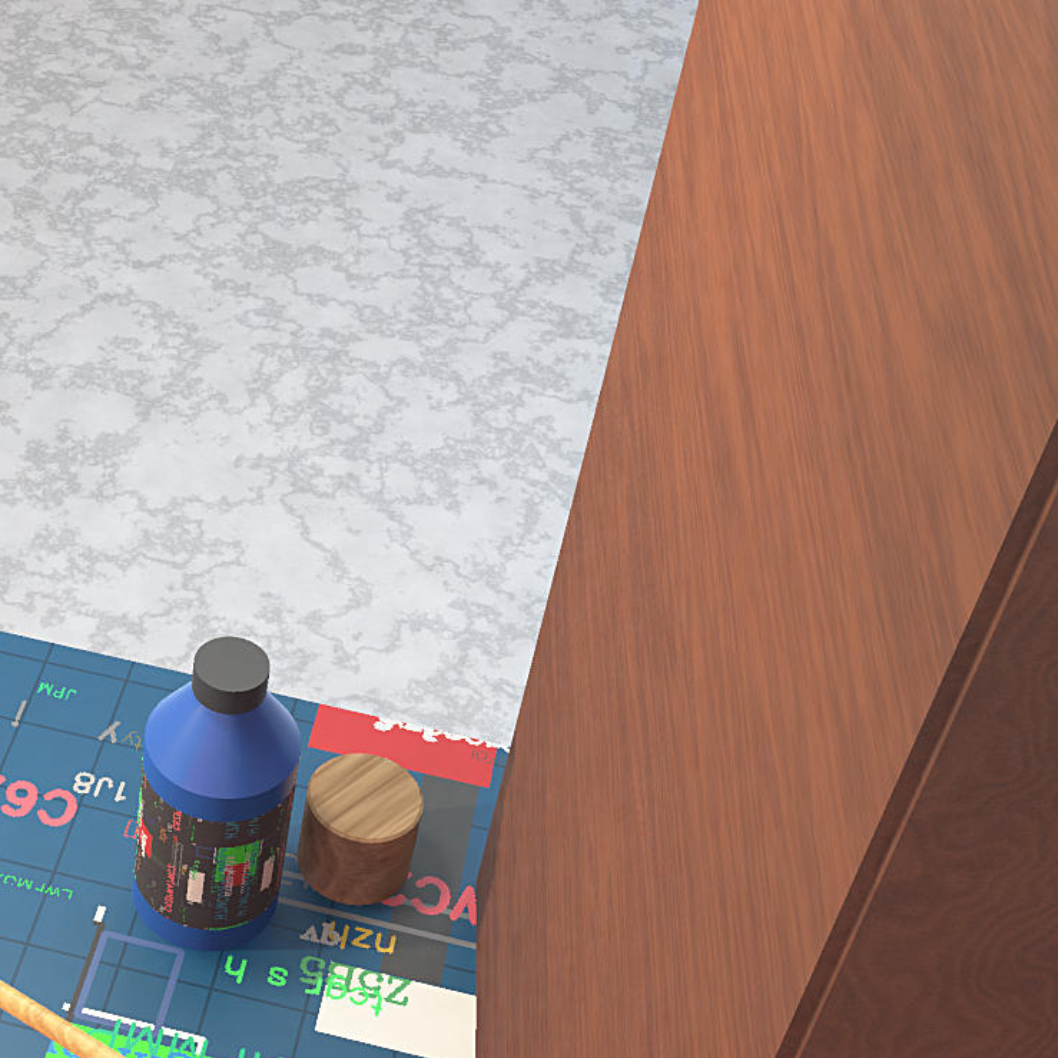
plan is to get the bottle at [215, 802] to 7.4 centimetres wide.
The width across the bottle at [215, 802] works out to 6.1 centimetres.
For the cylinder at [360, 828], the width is 4.8 centimetres.
